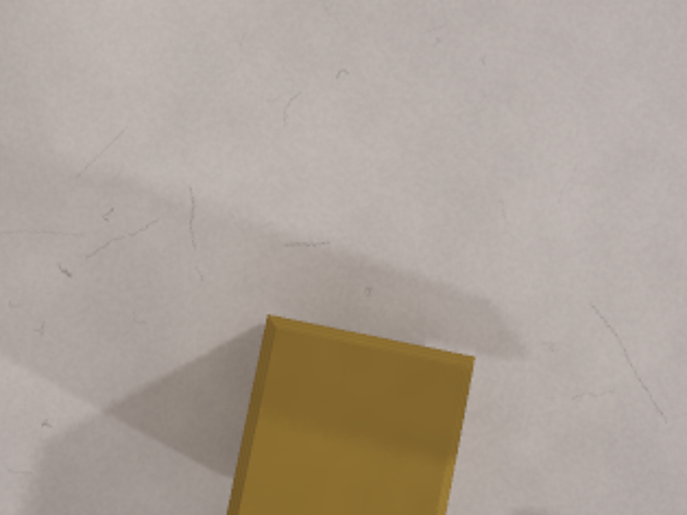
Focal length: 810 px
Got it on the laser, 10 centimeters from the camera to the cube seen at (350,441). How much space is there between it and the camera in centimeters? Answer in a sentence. The depth of the cube seen at (350,441) is 10 centimeters.
